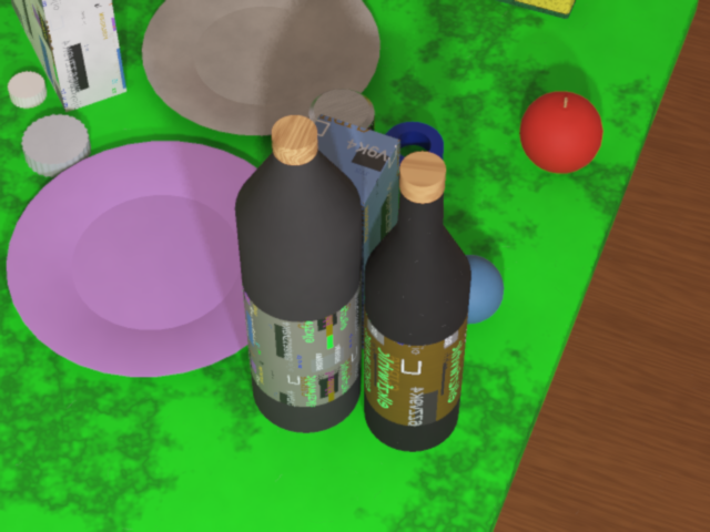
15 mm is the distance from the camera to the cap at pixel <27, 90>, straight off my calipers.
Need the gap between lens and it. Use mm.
Roughly 1510 mm. The 15 mm figure must have the wrong number or unit.
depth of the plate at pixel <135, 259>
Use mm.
1406 mm
